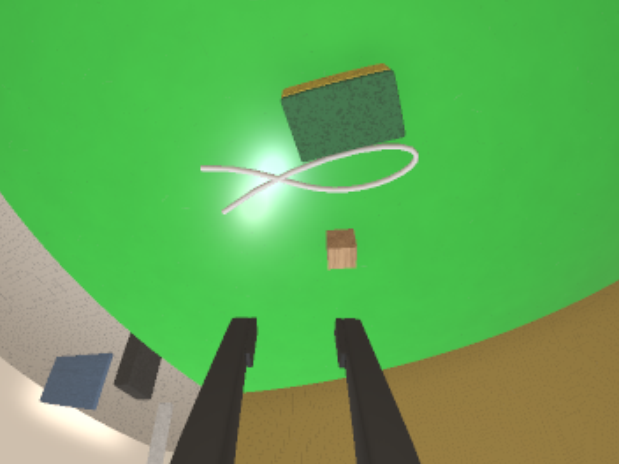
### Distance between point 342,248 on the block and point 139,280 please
310 mm

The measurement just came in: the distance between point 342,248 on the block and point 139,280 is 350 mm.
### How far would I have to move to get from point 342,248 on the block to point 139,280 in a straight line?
350 mm

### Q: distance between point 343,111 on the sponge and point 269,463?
747 mm

